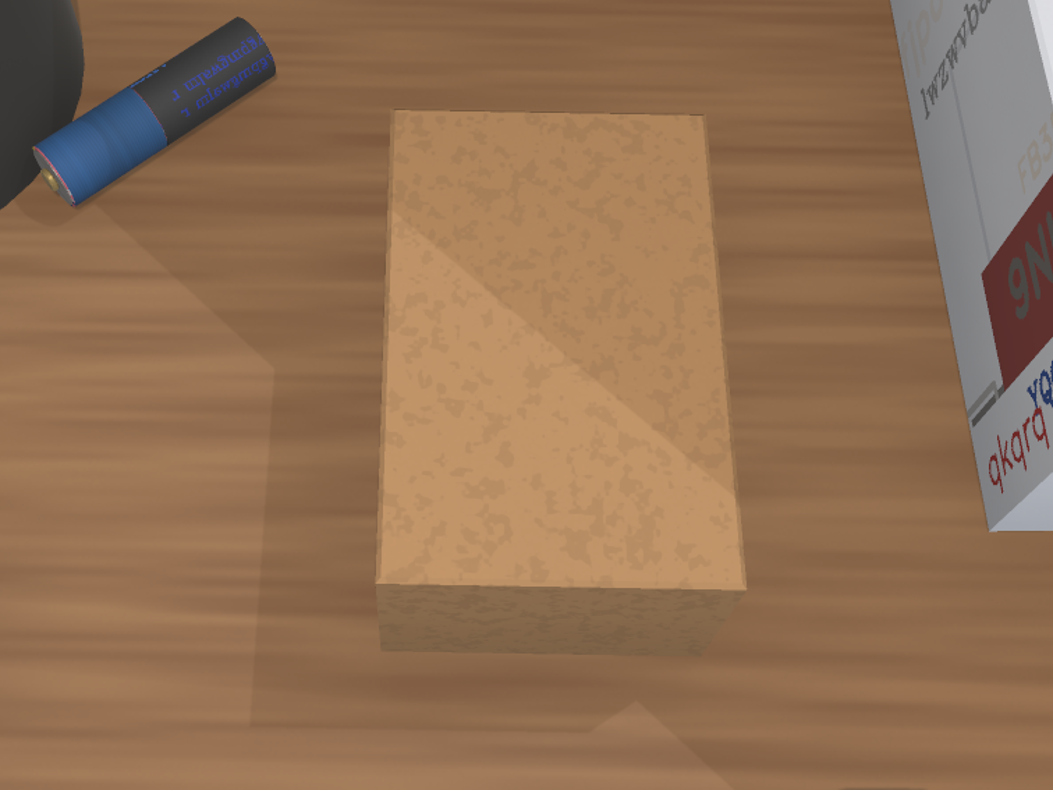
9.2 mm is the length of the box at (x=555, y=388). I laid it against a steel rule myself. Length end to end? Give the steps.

9.2 mm can't be right, so I'll go by the picture.
Depth: about 26.0 cm
Edges: (559, 654), (569, 112)
Span in pixels = sqrt((569 - 559)^2 + (654 - 112)^2) = 542 px
Focal length: about 1520 px
True span = depth * span in pixels / focal length = 26.0 * 542 / 1520 = 9.3 cm
